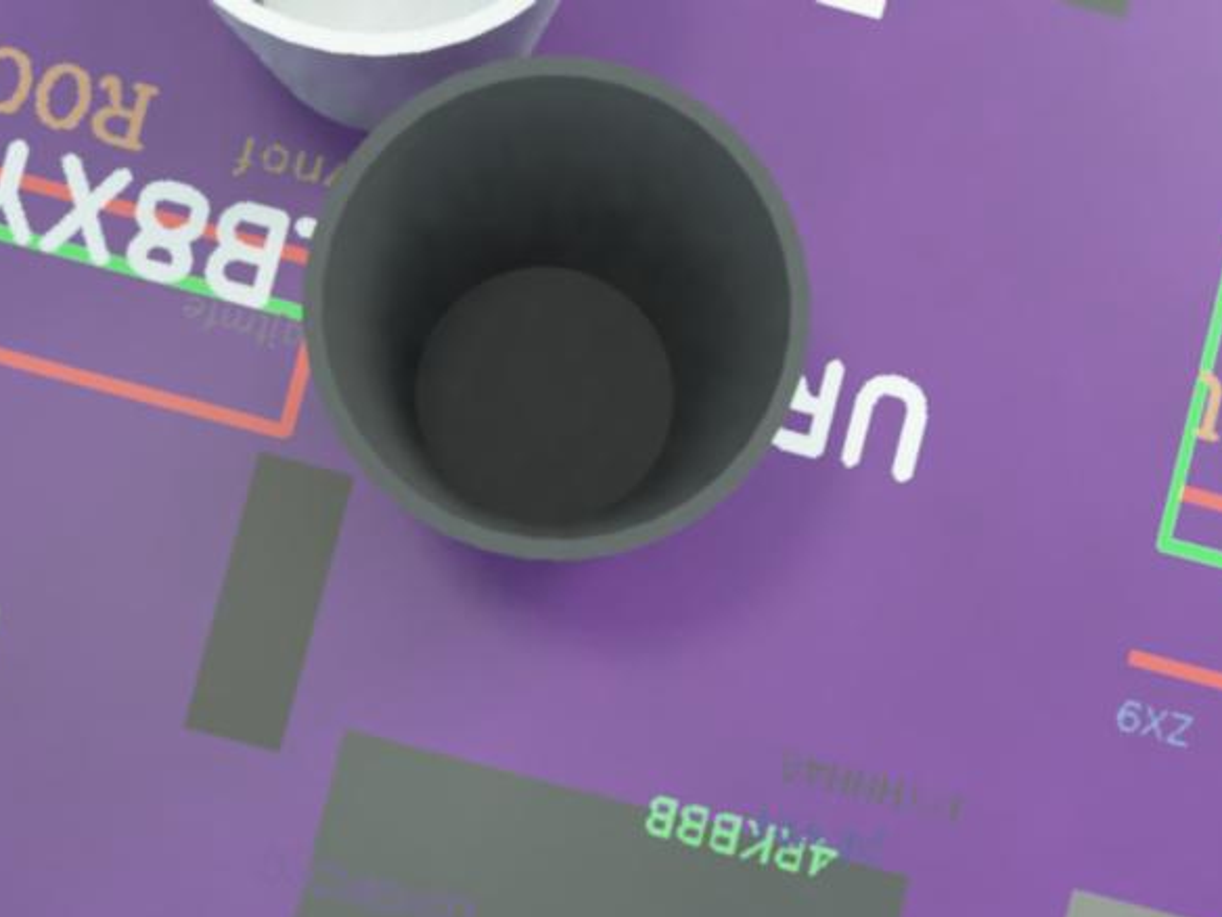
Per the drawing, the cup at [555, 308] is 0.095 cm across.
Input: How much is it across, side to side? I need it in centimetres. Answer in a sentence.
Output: About 7.6 cm, going by the photo. Is 0.095 cm a typo?
